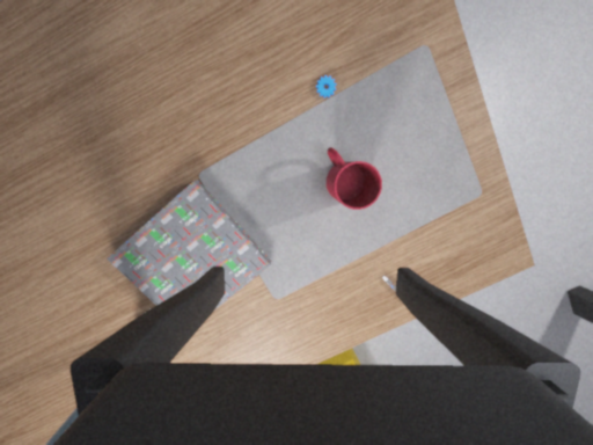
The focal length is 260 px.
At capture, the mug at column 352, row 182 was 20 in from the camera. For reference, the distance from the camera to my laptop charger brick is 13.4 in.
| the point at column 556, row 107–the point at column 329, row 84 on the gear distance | 59.3 in |
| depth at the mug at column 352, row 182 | 20 in |
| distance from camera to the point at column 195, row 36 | 17.7 in |
